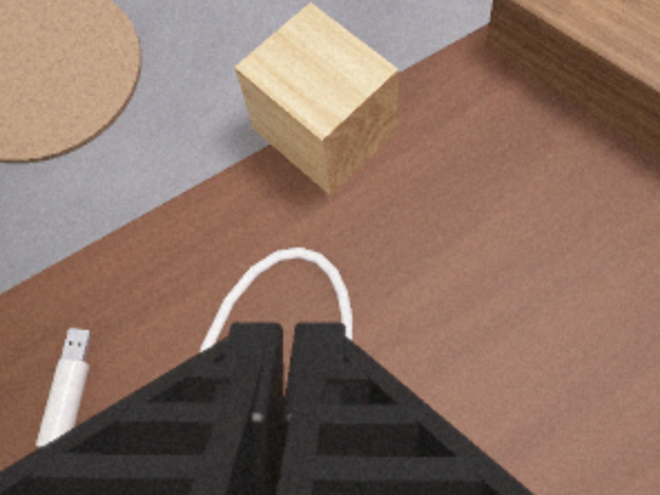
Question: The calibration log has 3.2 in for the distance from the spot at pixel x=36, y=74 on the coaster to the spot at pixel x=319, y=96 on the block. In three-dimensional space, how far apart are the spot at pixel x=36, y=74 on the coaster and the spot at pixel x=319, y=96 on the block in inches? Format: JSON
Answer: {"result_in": 3.2}

